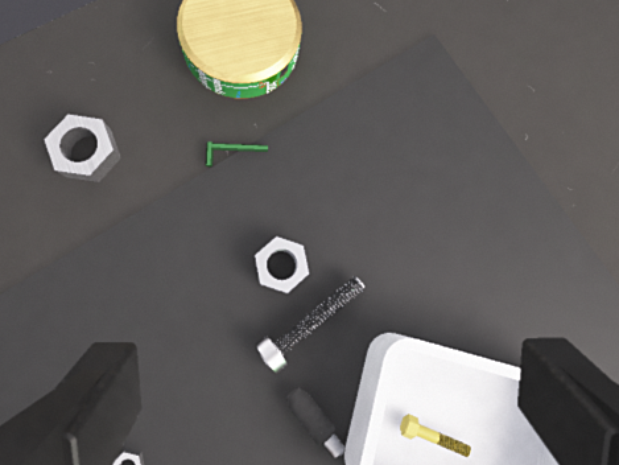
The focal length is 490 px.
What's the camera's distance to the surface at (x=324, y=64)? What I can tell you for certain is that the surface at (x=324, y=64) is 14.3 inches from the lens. 14.3 inches
